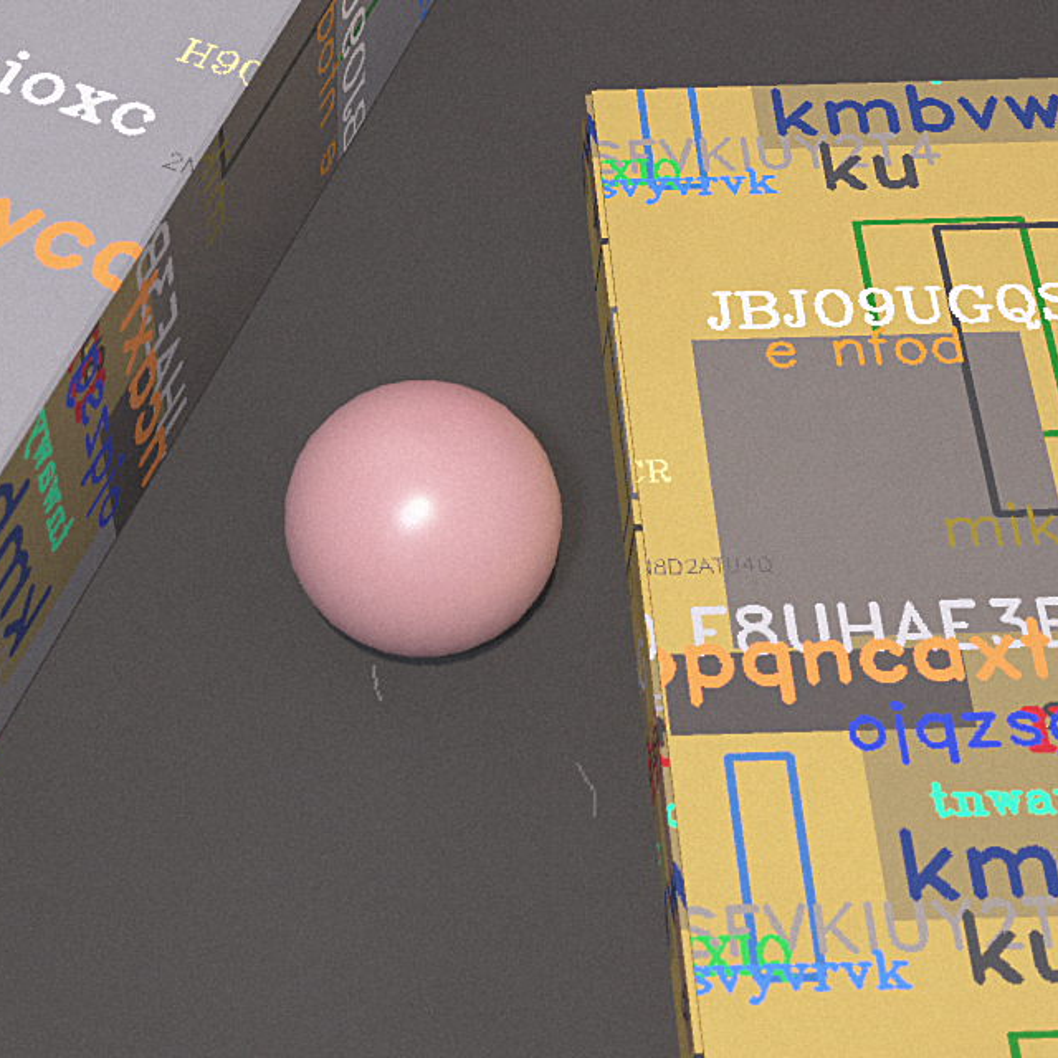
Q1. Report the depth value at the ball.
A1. 31.9 cm

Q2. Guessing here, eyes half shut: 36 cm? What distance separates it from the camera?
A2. 31.9 cm

